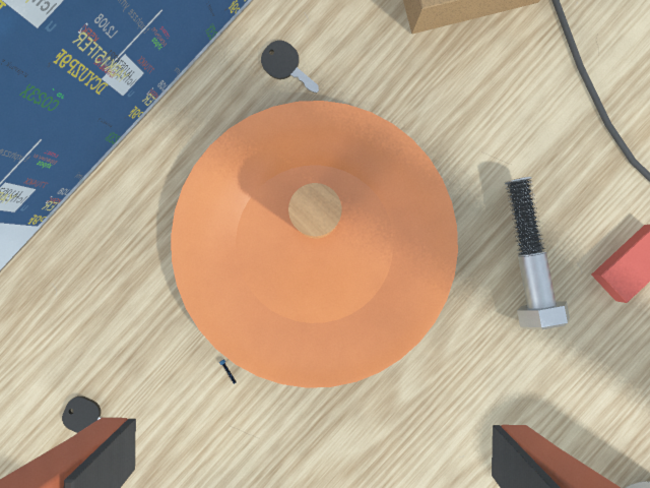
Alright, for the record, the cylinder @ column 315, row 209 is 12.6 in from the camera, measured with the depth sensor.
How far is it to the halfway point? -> That would be 6.3 in.
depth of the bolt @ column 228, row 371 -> In camera coordinates, the bolt @ column 228, row 371 has a depth of 14.5 in.
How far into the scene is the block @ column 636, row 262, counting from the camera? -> The range from the camera to the block @ column 636, row 262 is 14.2 in.
